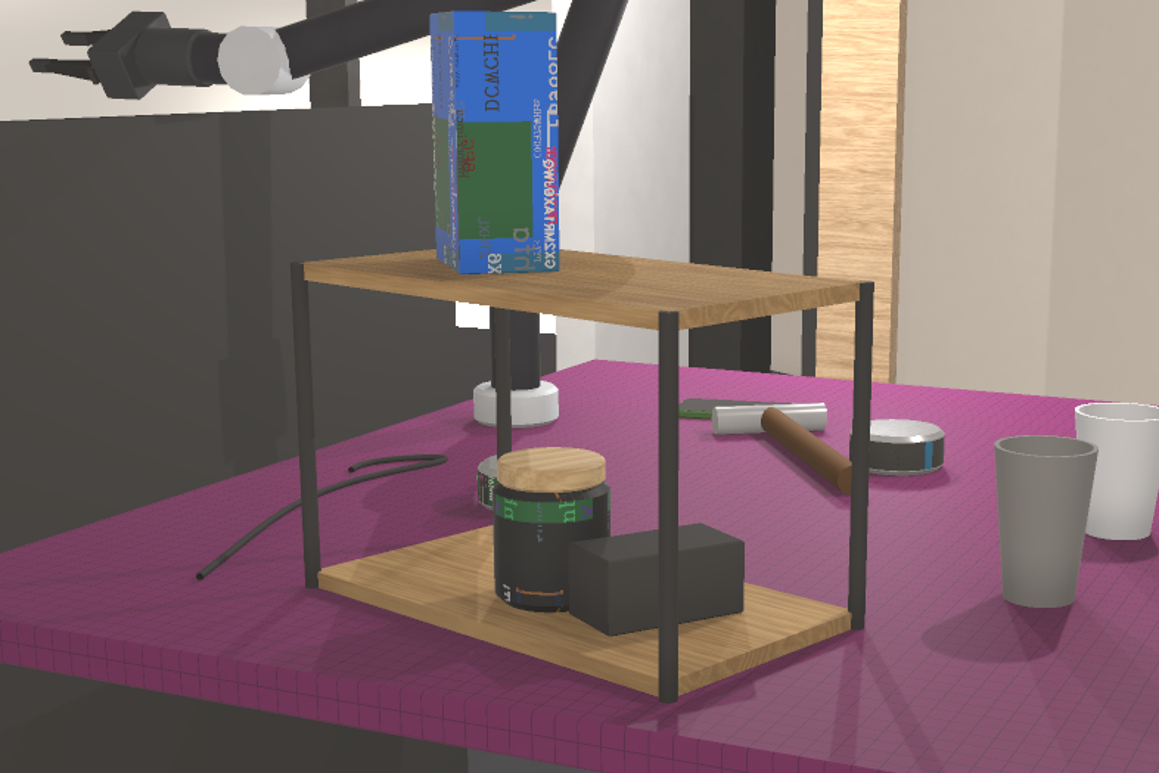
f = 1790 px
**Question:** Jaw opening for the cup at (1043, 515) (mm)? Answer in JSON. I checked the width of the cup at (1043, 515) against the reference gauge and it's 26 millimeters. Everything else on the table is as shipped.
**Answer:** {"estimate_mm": 26}

